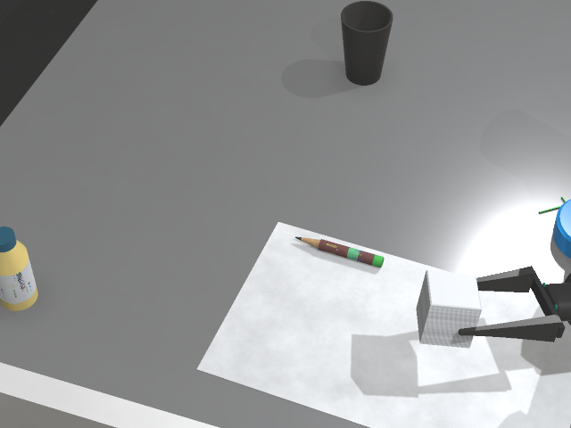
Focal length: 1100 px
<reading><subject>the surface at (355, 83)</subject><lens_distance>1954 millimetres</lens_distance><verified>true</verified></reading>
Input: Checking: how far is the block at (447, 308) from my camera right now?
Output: The depth is 1306 millimetres.
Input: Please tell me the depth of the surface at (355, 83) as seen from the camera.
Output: The depth is 1954 millimetres.
